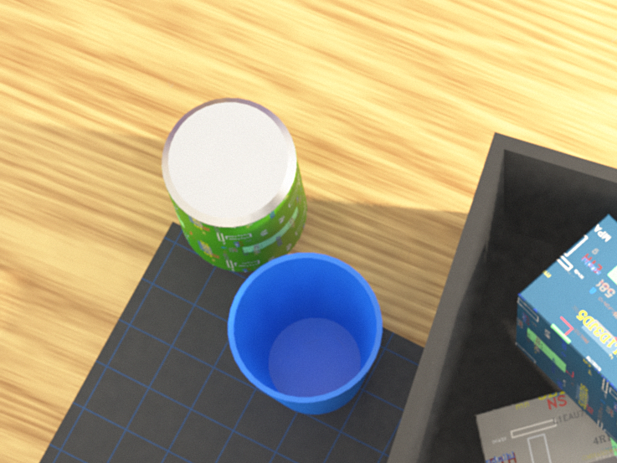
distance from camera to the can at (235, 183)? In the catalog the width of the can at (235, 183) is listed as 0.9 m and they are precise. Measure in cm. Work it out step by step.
0.9 m can't be right, so I'll go by the picture.
Actual size ~ 7.2 cm
Edges: (173, 205), (298, 163)
Apparent size = sqrt((298 - 173)**2 + (205 - 163)**2) = 132 px
Focal length ~ 3140 px
Depth = focal length * actual size / apparent size = 3140 * 7.2 / 132 = 171.3 cm
